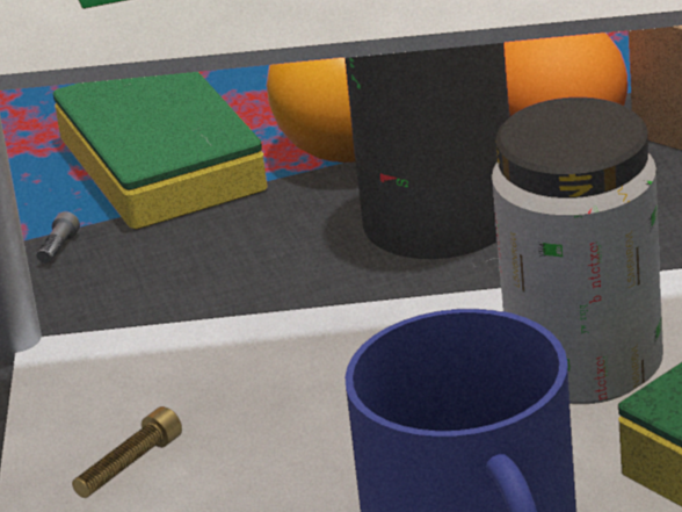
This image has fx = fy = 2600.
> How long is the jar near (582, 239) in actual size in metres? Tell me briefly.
0.132 metres.
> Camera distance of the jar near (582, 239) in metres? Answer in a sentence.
Its depth is about 1.082 metres.
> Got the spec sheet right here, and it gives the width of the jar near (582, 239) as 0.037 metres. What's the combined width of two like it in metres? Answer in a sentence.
That comes to 0.074 metres.
